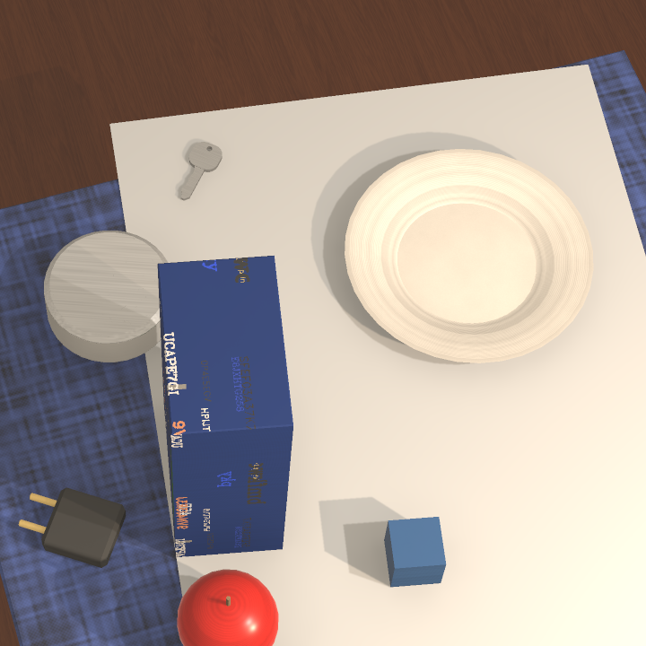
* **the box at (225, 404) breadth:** 2.7 inches
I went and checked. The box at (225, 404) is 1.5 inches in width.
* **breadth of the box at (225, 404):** 1.5 inches
